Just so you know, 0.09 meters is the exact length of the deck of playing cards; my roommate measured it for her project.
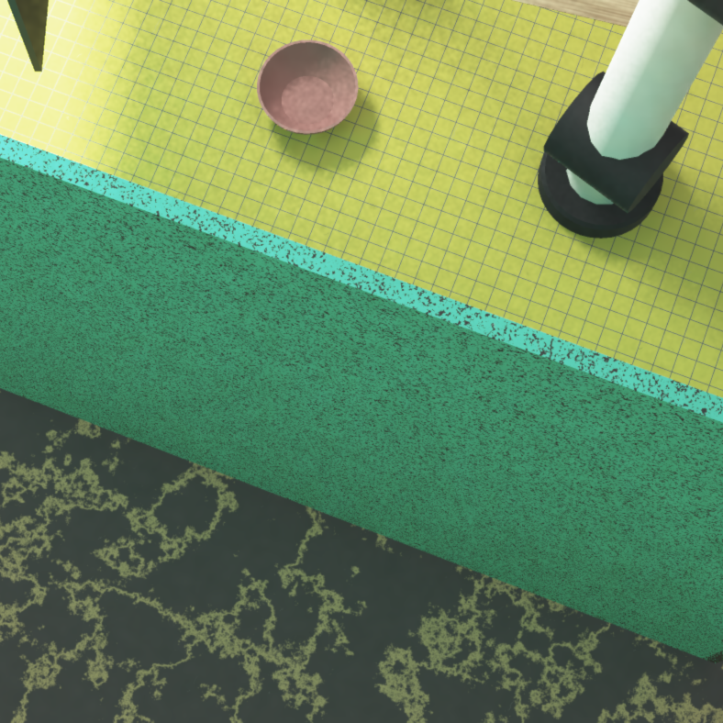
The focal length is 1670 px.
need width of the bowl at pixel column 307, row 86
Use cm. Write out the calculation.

Distance from the camera ≈ 183.3 cm
Endpoints: (273, 52), (342, 121)
Size in the image = √((342 − 273)² + (121 − 52)²) = 98 px
Physical size = distance from the camera × size in the image ÷ focal length = 183.3 × 98 ÷ 1670 = 10.8 cm
